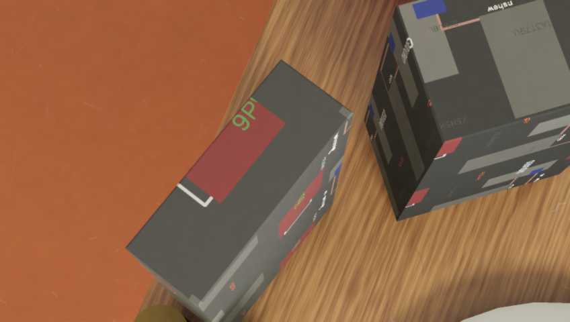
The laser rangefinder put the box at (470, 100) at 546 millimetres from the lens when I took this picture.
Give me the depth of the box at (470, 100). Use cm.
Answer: 54.6
